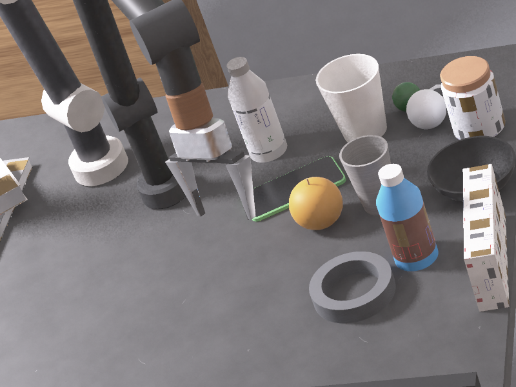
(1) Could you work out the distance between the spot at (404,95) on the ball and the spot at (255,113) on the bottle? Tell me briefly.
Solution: They're about 0.22 metres apart.
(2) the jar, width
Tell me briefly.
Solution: About 0.07 metres.
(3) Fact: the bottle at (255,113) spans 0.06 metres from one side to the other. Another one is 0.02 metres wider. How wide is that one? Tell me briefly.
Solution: It works out to 0.08 metres.
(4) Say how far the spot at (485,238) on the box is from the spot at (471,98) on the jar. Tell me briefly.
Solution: Straight line: 0.33 metres.
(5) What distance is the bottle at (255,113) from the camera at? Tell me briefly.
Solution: It's 2.58 metres away.
